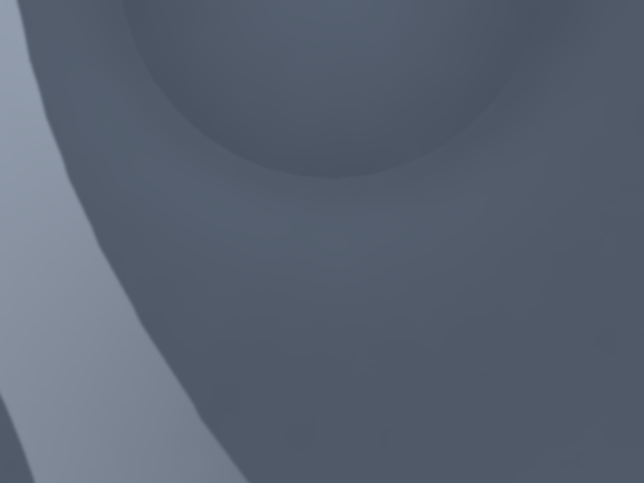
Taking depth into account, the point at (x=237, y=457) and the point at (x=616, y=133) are 5.4 centimetres apart.
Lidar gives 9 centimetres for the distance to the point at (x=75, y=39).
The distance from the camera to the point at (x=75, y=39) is 9 centimetres.
